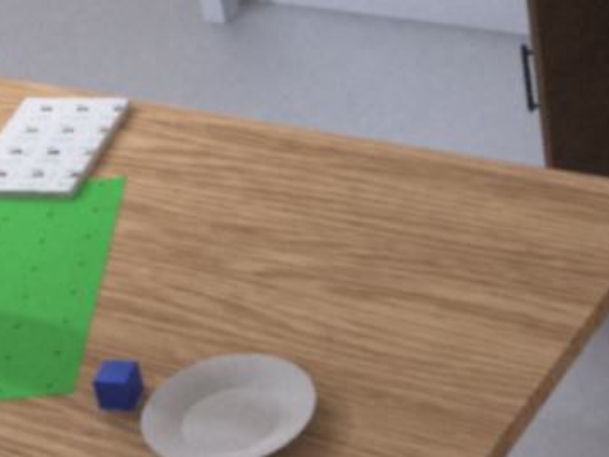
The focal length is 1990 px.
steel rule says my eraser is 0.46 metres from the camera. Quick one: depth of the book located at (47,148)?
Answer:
2.55 metres
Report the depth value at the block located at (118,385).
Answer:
2.06 metres
